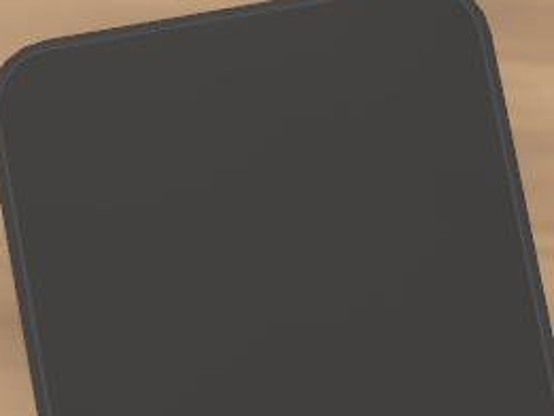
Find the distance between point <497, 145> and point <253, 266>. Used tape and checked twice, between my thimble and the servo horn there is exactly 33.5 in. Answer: 1.5 in
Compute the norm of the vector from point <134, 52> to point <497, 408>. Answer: 2.8 in
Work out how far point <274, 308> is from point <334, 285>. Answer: 0.4 in
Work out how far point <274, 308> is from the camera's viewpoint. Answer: 16.6 in
